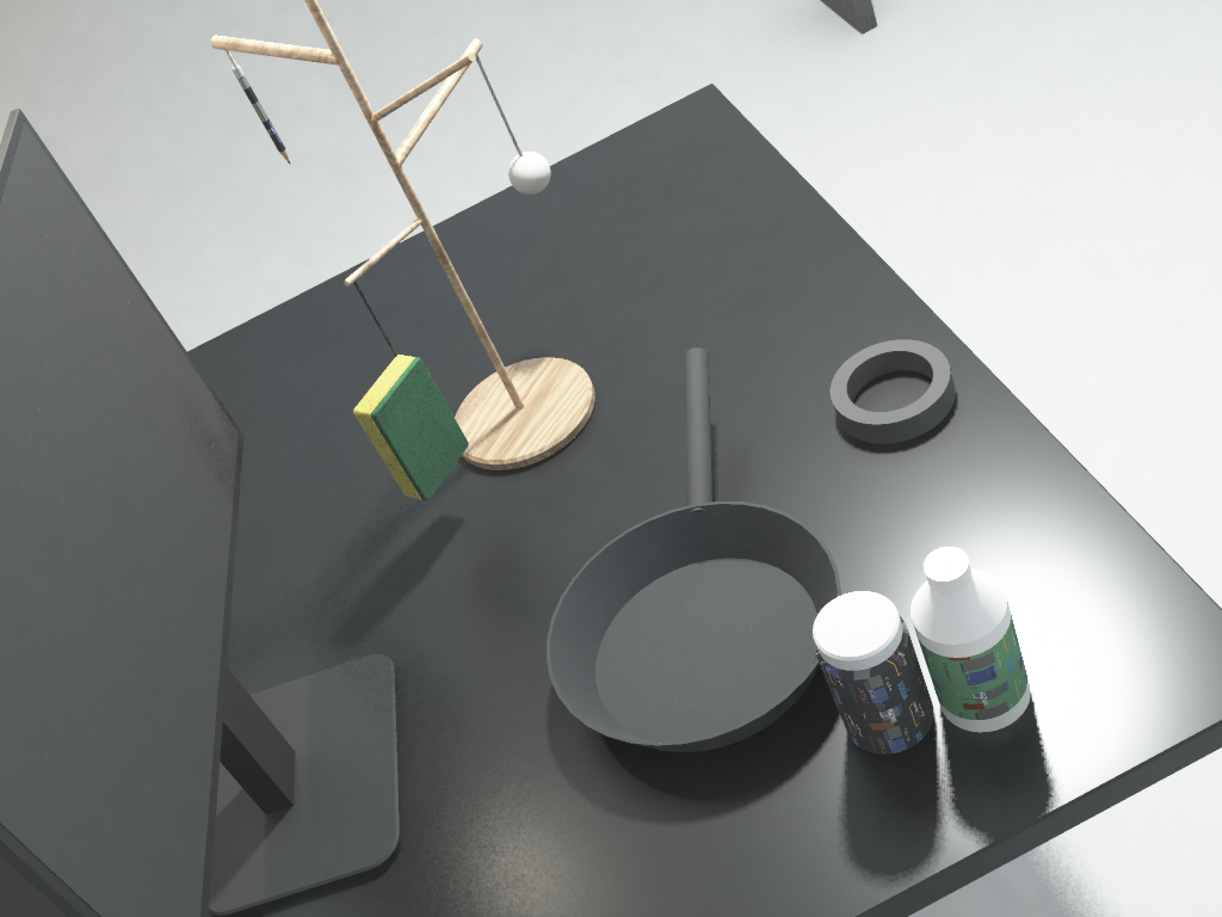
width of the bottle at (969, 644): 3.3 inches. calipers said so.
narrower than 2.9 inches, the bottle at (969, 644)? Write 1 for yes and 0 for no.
0
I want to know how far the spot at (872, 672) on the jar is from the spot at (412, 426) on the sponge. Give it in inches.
25.5 inches
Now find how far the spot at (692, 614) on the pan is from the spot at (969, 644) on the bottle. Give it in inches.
14.9 inches
